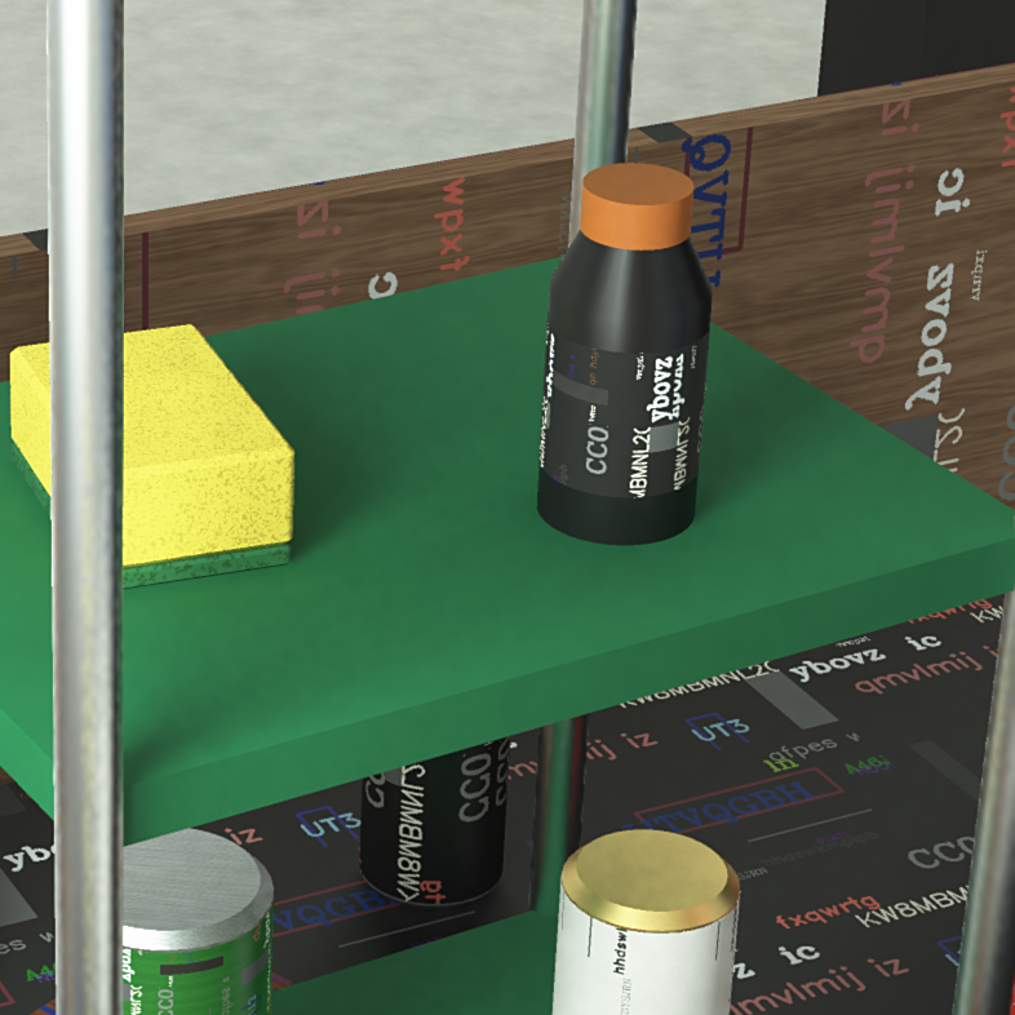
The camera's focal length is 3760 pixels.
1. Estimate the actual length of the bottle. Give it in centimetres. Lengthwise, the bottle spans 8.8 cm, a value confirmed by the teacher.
8.8 cm end to end.
